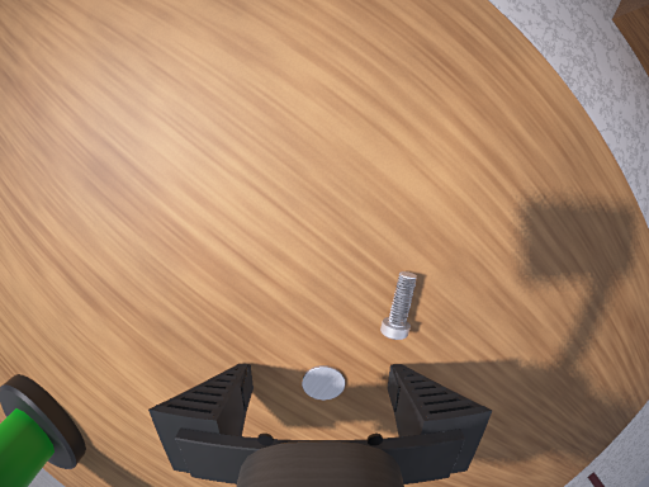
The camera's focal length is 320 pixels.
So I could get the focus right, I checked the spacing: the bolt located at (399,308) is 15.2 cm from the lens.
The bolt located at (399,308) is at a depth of 15.2 cm.
